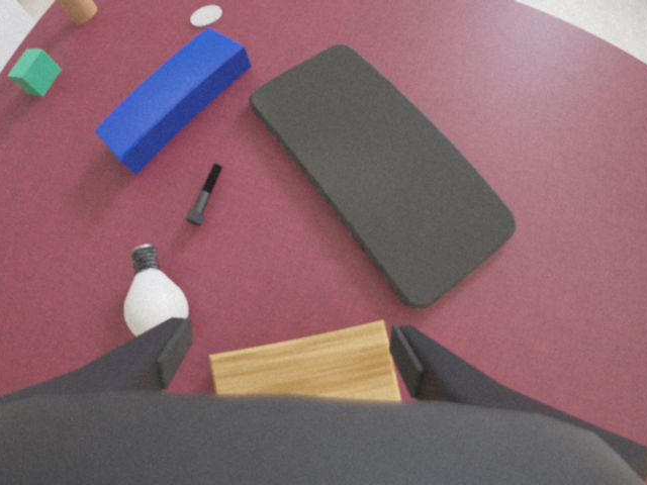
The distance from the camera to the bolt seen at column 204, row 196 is 185 millimeters.
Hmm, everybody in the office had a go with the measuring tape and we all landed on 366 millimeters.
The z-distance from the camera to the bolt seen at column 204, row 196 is 366 millimeters.
